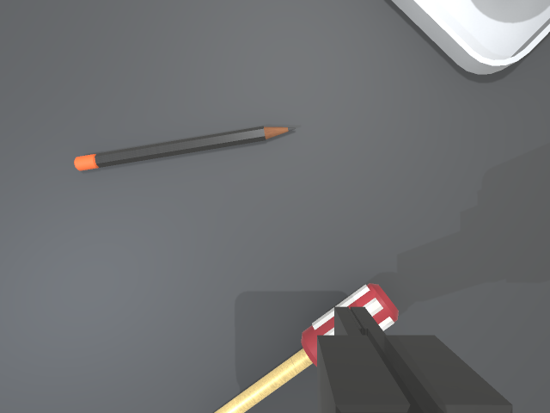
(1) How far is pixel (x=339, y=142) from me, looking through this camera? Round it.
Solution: About 21 cm
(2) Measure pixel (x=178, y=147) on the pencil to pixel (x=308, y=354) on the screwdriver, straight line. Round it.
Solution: About 12 cm
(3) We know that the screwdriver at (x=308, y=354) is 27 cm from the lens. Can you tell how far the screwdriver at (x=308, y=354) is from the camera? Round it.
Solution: 27 cm
